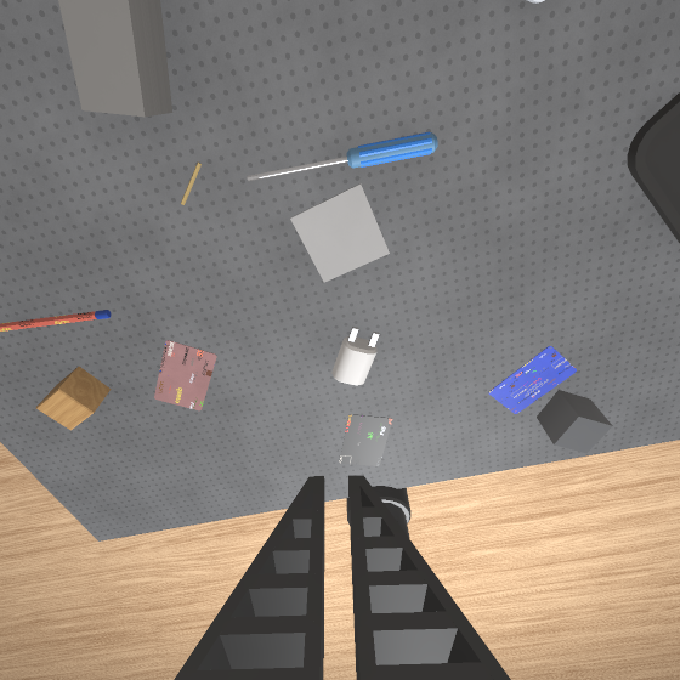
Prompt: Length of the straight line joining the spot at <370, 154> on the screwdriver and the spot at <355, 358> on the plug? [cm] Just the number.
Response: 18.9

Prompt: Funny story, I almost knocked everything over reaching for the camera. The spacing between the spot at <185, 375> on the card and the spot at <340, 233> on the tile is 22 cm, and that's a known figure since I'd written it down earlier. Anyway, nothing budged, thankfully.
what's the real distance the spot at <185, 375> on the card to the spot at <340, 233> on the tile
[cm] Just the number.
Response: 22

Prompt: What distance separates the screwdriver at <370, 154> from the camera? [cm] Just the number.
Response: 29.7

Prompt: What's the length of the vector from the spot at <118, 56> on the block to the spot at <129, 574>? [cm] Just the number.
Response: 214

